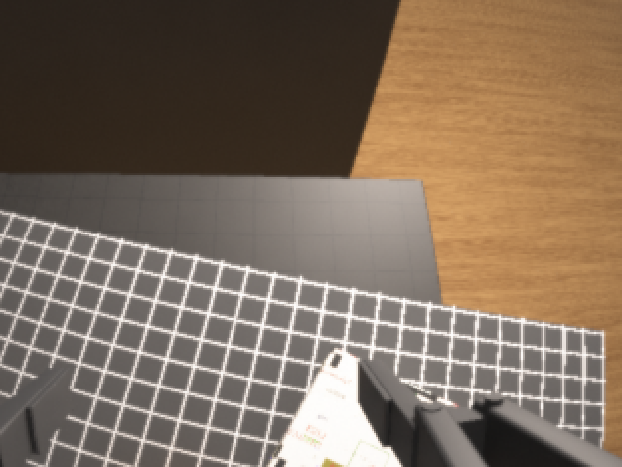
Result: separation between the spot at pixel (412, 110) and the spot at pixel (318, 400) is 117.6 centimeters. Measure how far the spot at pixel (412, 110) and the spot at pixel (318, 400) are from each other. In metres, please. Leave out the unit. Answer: 1.176
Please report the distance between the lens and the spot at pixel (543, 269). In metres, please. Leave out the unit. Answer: 1.233
